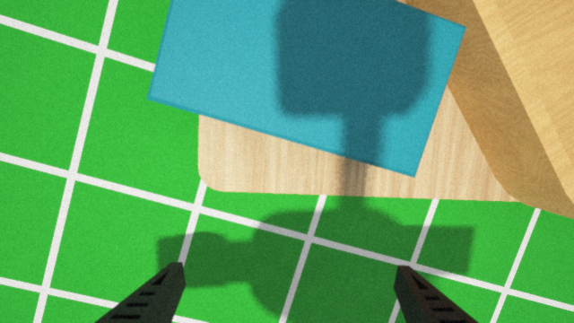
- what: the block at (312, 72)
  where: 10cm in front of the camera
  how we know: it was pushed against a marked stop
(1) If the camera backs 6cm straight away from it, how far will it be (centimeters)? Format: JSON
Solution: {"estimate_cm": 16}
